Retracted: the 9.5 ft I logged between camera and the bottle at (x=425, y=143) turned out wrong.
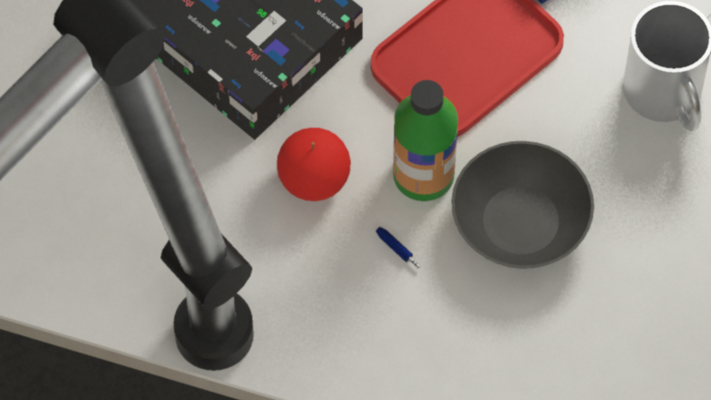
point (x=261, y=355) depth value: 8.6 ft
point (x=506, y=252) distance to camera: 8.7 ft
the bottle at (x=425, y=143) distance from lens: 8.5 ft
